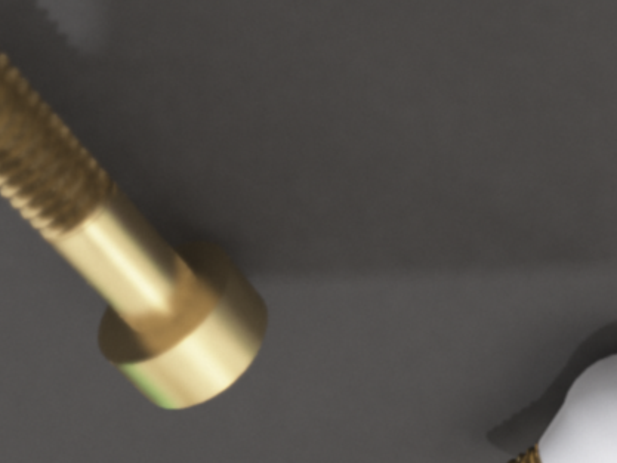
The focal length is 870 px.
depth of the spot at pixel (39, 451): 16.3 centimeters
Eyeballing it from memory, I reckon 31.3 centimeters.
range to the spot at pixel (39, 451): 16.3 centimeters
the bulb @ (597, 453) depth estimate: 14 centimeters
